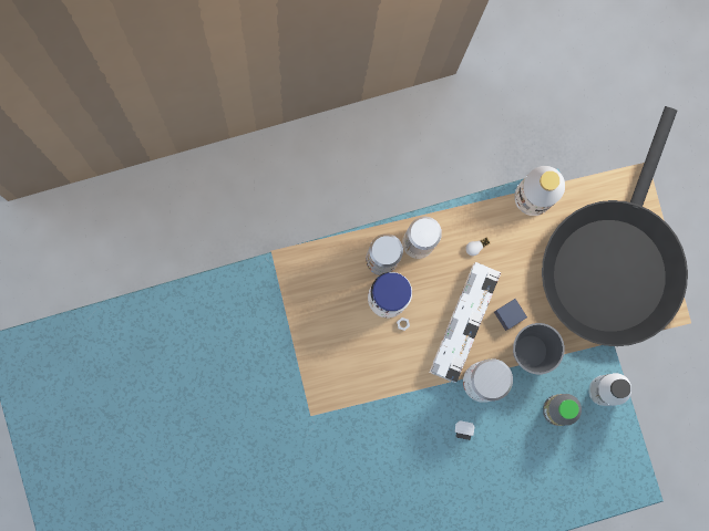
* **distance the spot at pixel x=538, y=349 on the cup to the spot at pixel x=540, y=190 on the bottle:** 0.28 metres
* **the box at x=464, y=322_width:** 0.04 metres
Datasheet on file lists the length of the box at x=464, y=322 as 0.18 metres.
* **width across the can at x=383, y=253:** 0.05 metres
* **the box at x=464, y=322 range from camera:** 2.25 metres
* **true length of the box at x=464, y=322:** 0.18 metres
